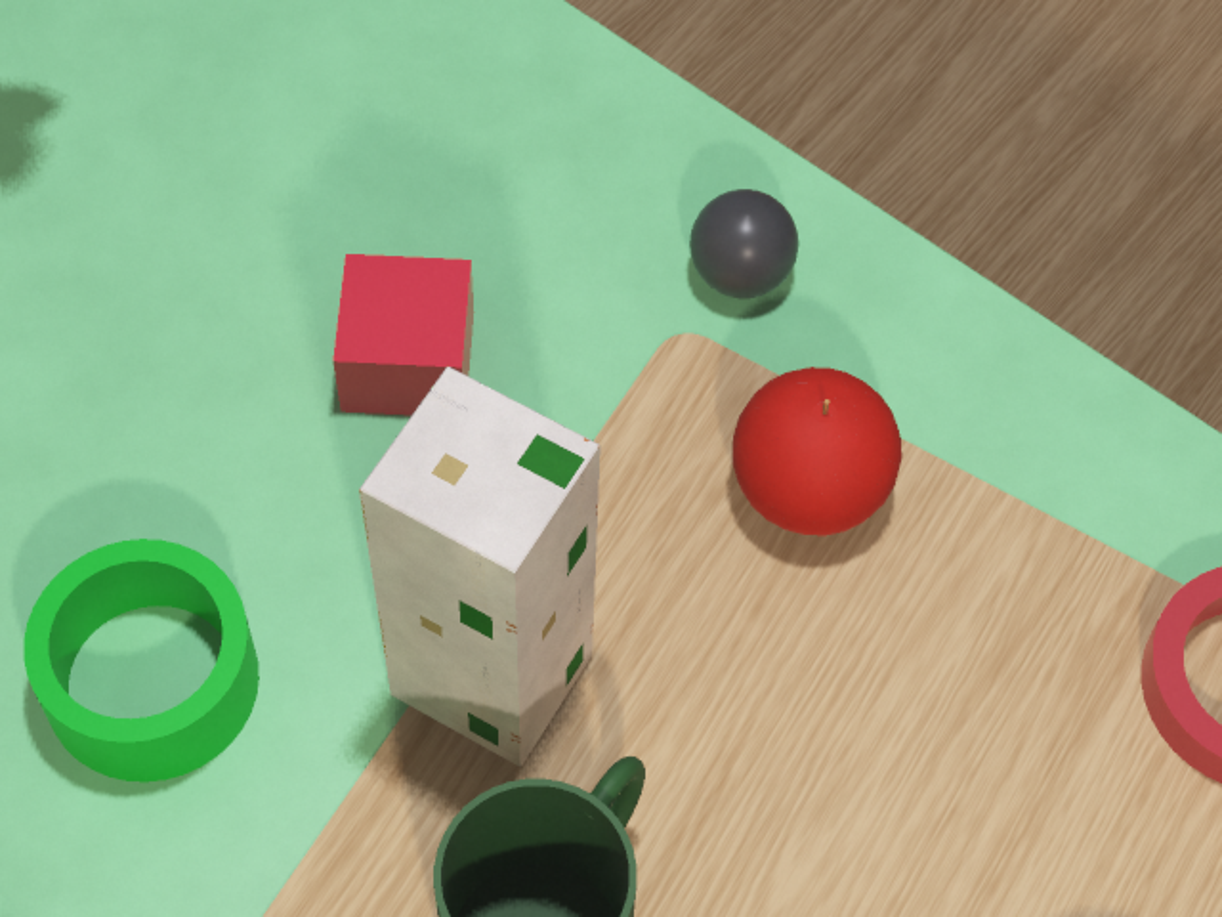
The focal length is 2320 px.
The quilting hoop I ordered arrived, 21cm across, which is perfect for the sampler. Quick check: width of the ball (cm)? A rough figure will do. 5
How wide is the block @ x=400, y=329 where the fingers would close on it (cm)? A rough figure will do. 6
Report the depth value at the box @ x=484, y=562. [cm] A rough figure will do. 88
